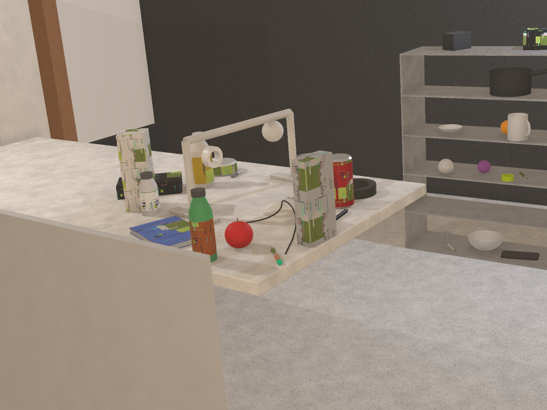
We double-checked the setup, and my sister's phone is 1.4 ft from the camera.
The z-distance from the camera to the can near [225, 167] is 7.3 ft.
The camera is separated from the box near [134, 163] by 6.3 ft.
